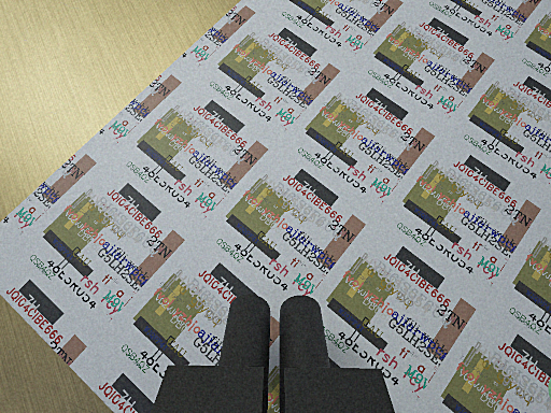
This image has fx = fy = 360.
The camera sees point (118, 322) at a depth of 13.2 centimetres.
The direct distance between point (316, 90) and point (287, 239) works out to 6.9 centimetres.
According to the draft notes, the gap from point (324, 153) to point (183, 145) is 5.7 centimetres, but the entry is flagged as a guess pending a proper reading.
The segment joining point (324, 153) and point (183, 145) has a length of 6 centimetres.
